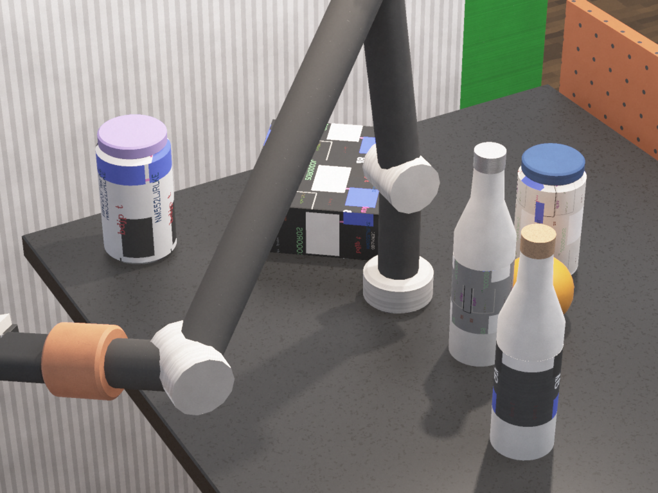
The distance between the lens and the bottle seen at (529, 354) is 148 cm.
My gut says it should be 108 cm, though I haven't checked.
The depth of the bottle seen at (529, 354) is 148 cm.
